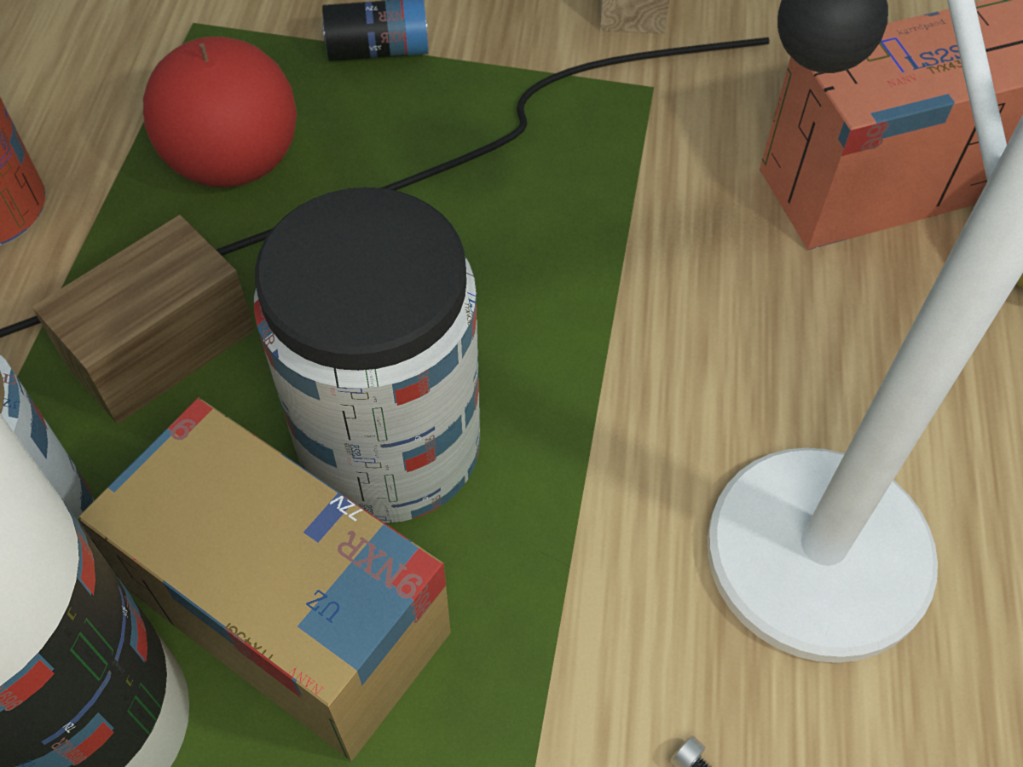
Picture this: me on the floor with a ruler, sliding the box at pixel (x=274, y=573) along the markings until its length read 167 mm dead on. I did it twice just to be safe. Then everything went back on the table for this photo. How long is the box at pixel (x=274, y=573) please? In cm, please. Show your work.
Physical size ≈ 16.7 cm (from the question)
So the length is 16.7 cm.
